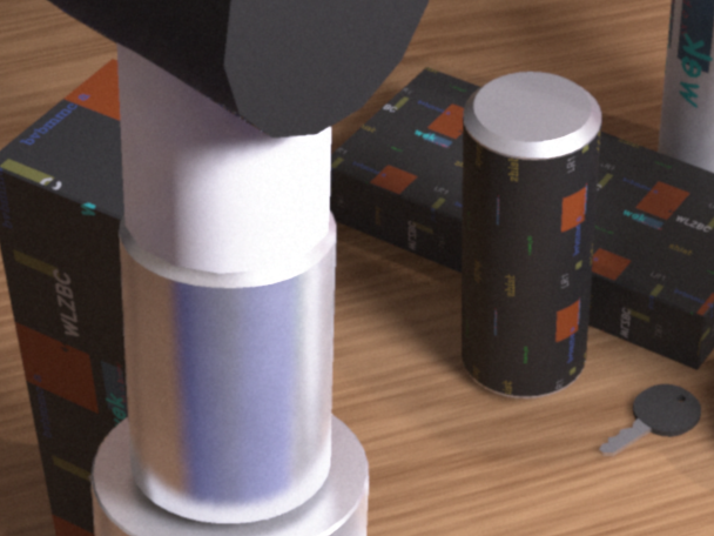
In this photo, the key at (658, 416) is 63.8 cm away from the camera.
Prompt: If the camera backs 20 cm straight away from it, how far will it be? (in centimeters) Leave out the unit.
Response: 83.8

